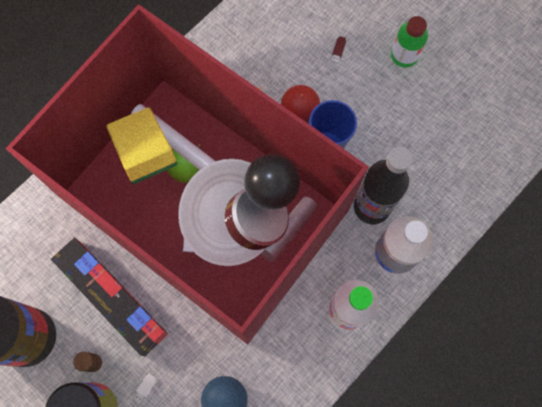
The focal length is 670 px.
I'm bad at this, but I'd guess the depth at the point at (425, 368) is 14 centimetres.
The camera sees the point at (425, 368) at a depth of 166 centimetres.
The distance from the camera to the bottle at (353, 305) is 87 centimetres.
